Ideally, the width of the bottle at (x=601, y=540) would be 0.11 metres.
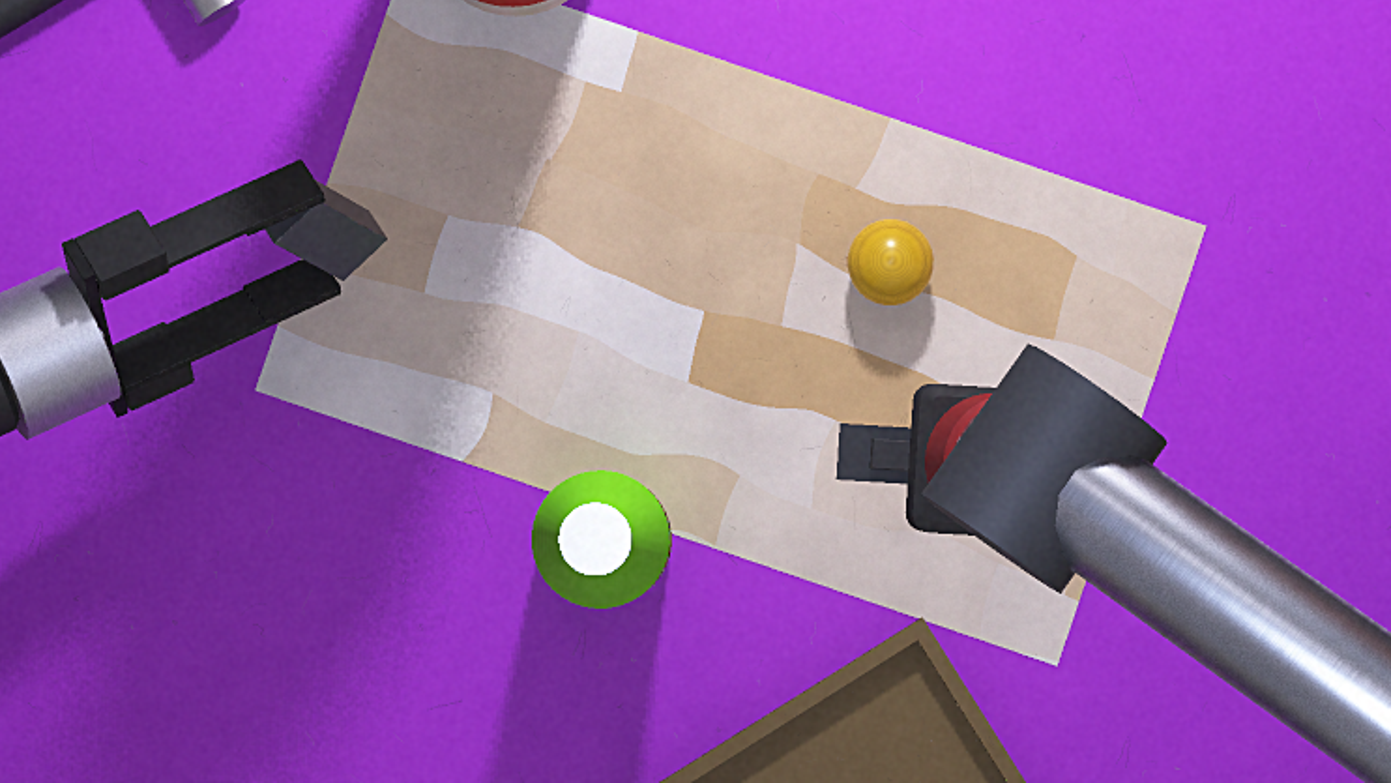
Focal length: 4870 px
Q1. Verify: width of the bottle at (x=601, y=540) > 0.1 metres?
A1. No.

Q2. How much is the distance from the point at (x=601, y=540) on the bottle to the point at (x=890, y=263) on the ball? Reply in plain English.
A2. Straight-line distance, the point at (x=601, y=540) on the bottle to the point at (x=890, y=263) on the ball: 0.26 metres.

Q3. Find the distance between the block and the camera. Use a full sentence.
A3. The block sits 2.16 metres from the camera.

